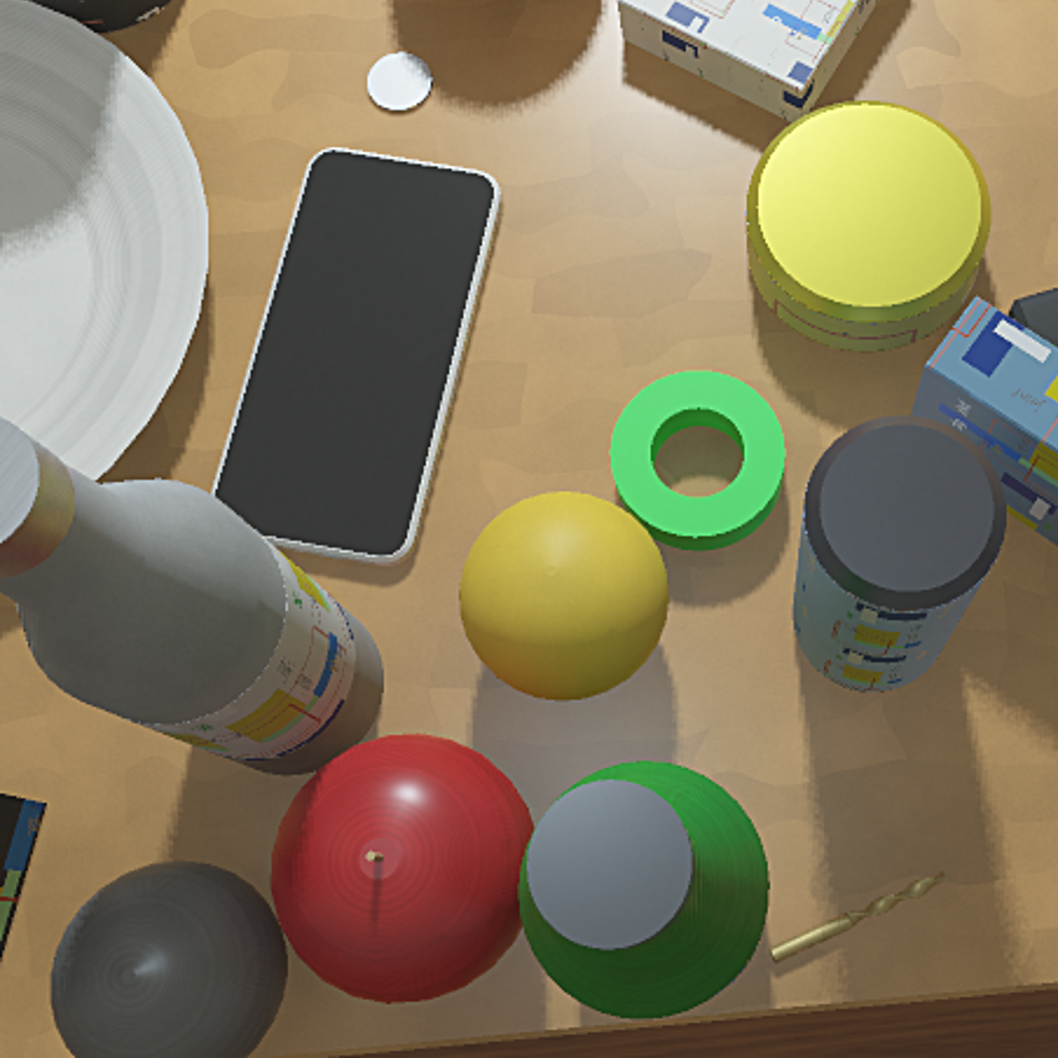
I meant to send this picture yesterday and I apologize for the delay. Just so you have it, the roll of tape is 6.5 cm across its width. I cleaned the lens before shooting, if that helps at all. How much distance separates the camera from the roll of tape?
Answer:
60.2 cm
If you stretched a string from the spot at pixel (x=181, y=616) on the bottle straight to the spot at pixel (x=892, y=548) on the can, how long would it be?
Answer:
19.6 cm
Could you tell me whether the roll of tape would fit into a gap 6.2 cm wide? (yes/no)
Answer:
no
